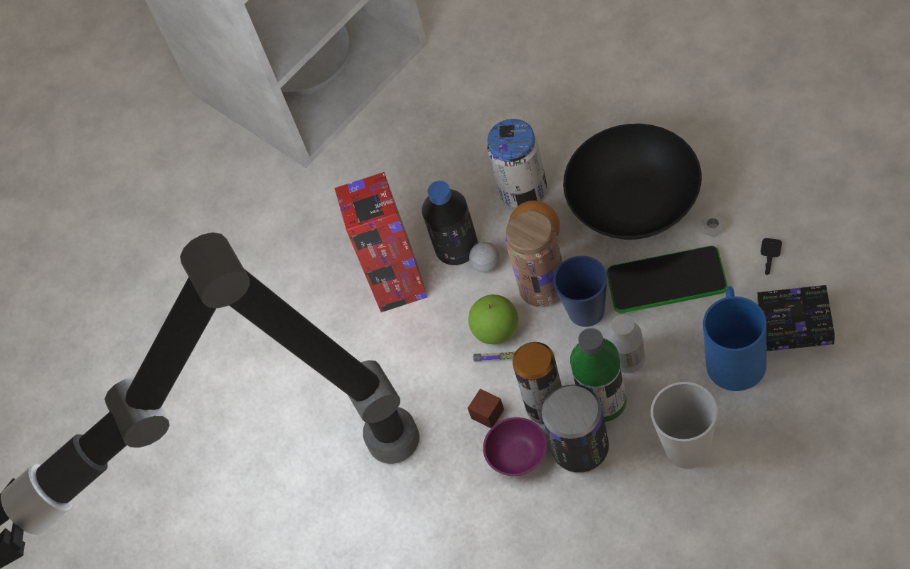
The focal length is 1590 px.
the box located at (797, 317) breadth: 0.08 meters
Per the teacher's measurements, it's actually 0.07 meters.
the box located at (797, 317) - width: 0.07 meters
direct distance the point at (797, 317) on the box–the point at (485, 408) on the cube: 0.36 meters
